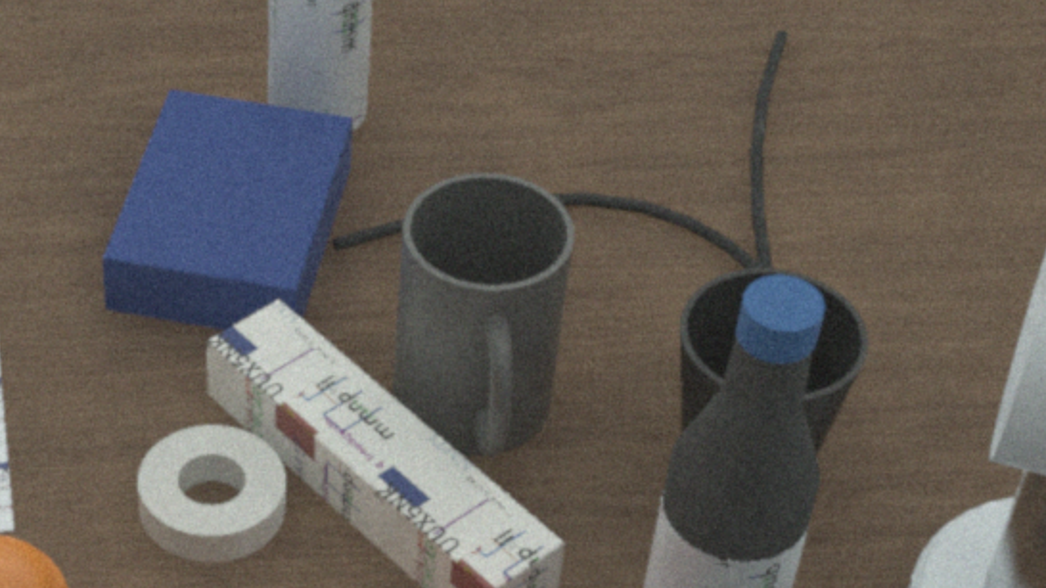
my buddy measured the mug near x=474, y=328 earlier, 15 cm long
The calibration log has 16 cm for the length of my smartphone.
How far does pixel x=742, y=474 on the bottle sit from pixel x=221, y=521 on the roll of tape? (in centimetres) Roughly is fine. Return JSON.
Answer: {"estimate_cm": 30}
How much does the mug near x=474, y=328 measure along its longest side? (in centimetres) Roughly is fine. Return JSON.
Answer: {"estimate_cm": 15}
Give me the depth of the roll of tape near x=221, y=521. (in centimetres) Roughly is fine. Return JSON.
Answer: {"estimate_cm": 132}
